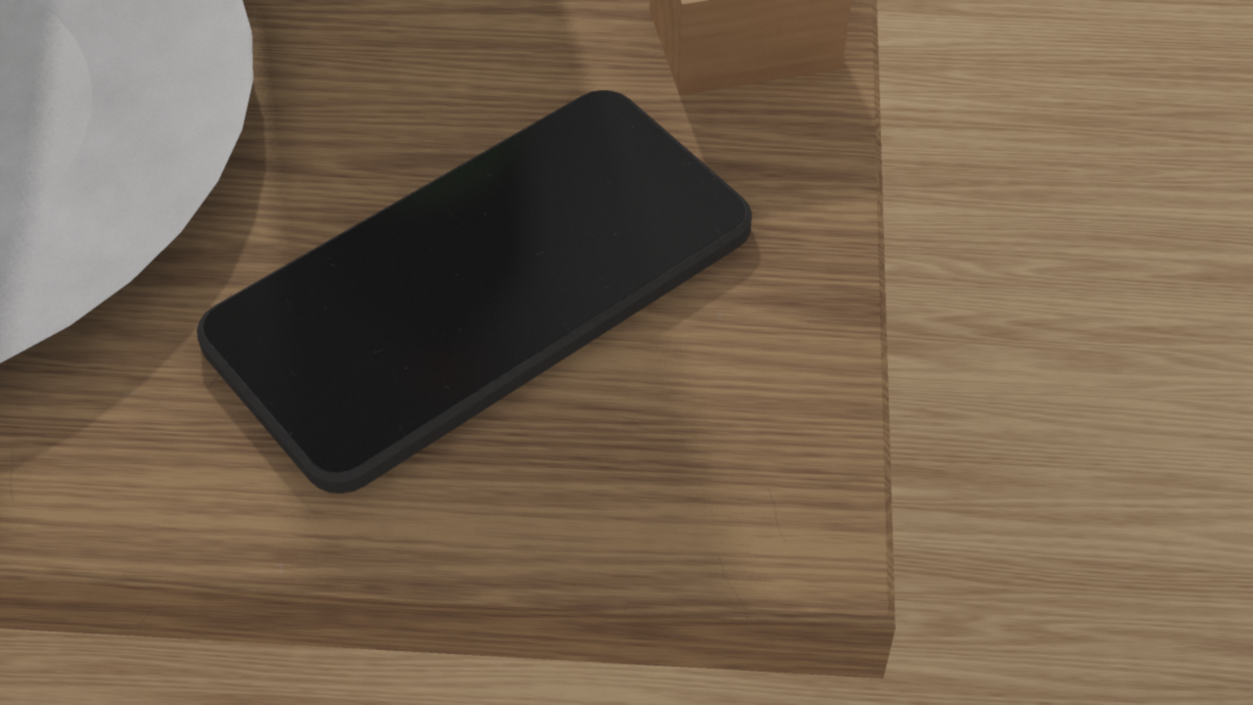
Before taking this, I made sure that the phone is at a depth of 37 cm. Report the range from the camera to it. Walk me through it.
Depth = 37.0 cm (from the question)
Answer: 37.0 cm
